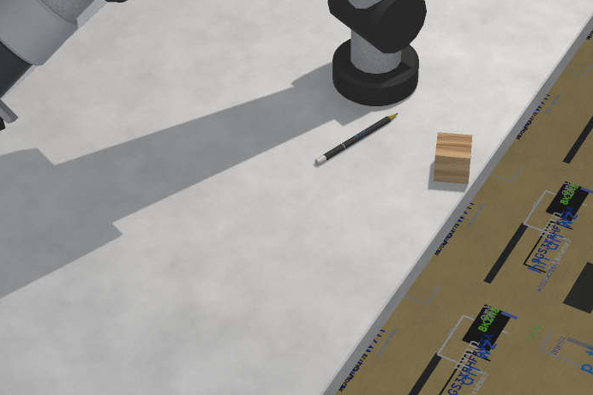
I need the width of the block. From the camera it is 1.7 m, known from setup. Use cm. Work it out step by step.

Depth = 170.0 cm, as given
Edge pixels: (435, 156), (470, 159)
Span in pixels = sqrt((470 - 435)**2 + (159 - 156)**2) = 35 px
Focal length ~ 1610 px
Real span = depth * span in pixels / focal length = 170.0 * 35 / 1610 = 3.7 cm
